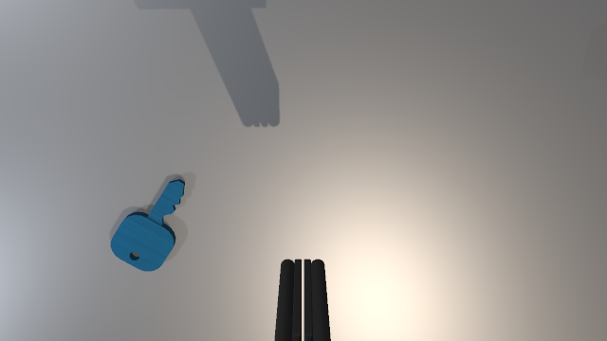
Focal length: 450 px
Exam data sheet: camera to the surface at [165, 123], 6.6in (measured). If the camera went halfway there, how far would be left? 3.3in
